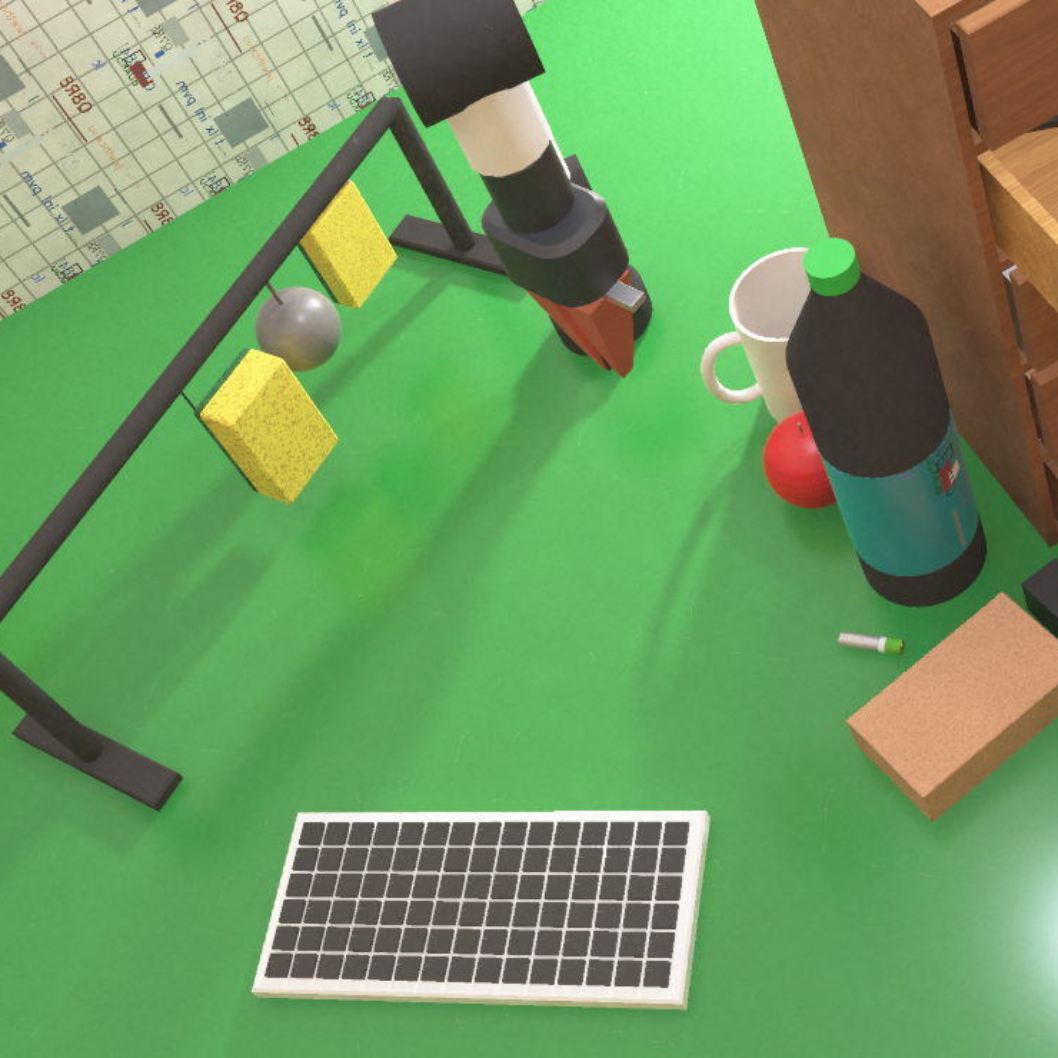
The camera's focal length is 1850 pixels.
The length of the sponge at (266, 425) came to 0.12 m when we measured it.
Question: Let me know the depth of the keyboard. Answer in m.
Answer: Around 1.35m.

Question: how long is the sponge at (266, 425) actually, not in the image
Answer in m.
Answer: 0.12m.

